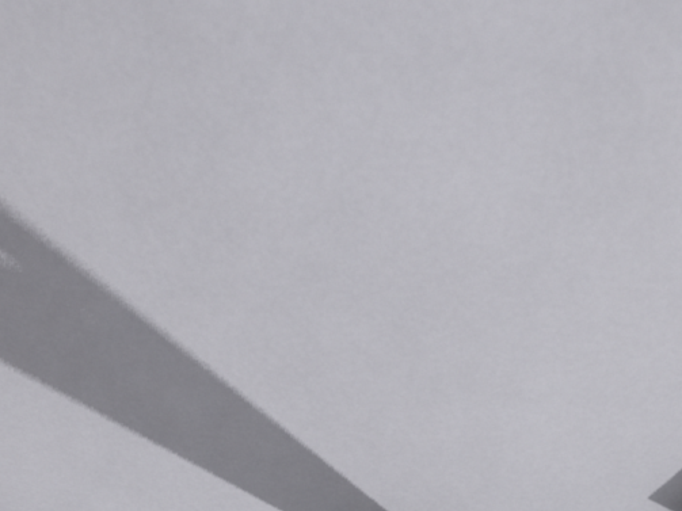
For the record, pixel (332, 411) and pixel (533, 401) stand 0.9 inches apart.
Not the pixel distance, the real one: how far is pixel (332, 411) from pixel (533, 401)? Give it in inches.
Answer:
0.9 inches.
